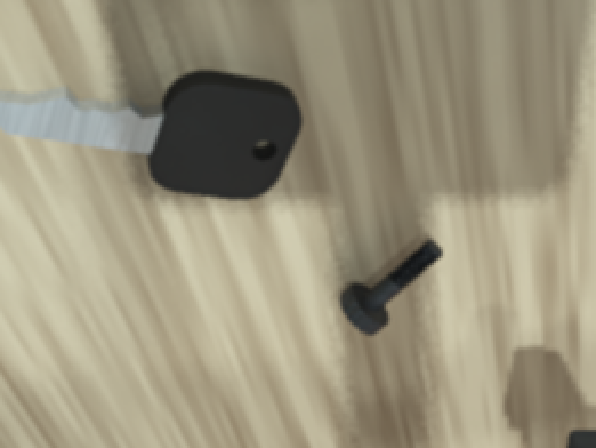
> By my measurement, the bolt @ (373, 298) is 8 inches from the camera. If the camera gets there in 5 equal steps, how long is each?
1.6 inches
